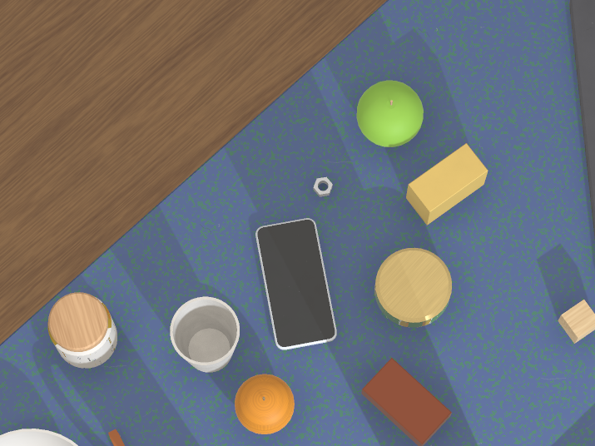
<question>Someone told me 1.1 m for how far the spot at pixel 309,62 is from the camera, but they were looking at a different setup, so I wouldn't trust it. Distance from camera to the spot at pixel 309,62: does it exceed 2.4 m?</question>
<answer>Yes</answer>
